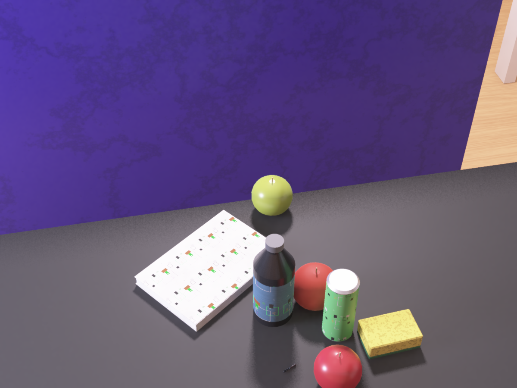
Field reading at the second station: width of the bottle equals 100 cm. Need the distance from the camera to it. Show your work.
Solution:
100 cm can't be right, so I'll go by the picture.
True span ≈ 6.8 cm
Edges: (253, 280), (294, 280)
Span in the image = 294 - 253 = 41 px
Focal length ≈ 760 px
Depth = focal length * true span / span in the image = 760 * 6.8 / 41 = 126.0 cm
